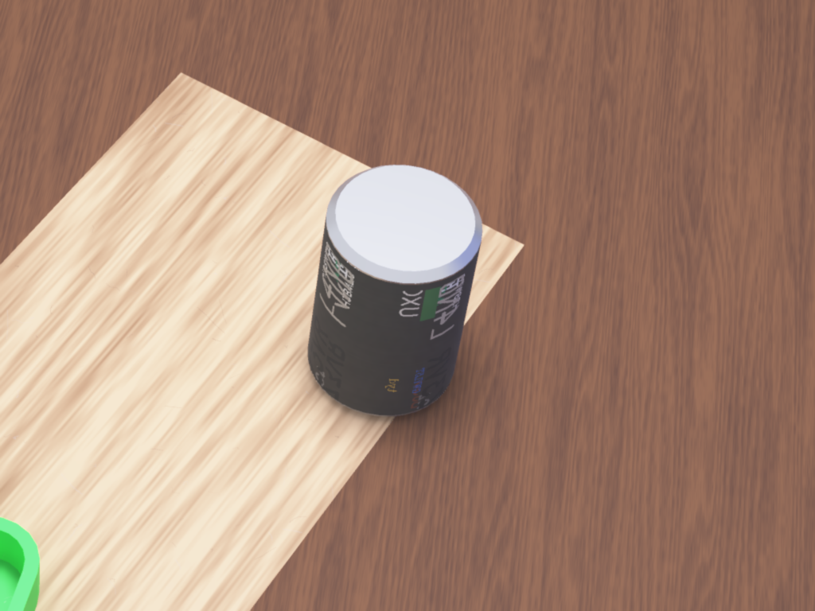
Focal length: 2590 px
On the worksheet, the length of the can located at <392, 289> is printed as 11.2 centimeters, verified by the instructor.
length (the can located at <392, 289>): 11.2 centimeters.
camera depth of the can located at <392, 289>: 105.8 centimeters.
